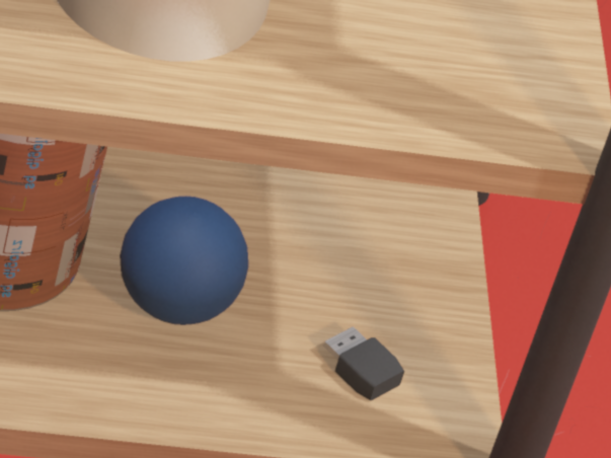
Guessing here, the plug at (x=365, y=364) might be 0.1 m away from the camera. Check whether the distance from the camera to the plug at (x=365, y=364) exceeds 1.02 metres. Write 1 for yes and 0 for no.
1
